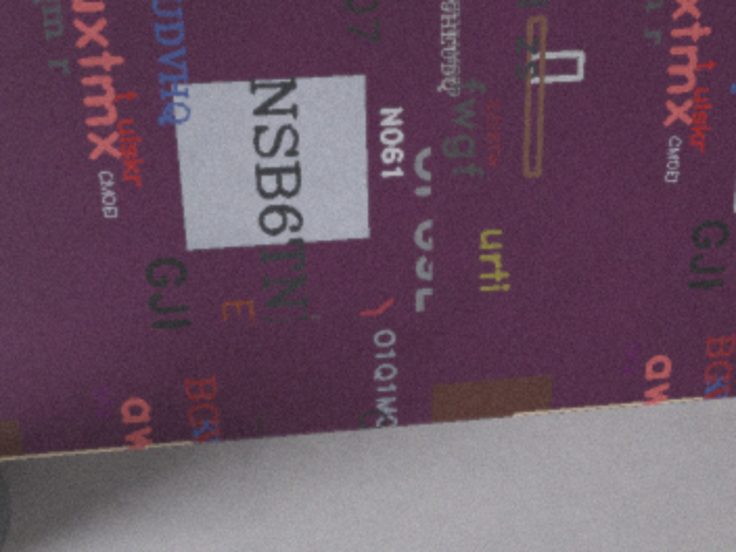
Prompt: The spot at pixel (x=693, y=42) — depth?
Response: The depth is 147 mm.

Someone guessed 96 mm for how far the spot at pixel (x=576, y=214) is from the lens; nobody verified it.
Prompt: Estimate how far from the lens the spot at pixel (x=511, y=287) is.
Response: The depth is 152 mm.

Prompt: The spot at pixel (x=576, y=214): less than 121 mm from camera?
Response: No.

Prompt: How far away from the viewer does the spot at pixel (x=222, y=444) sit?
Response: I'd estimate 198 mm.

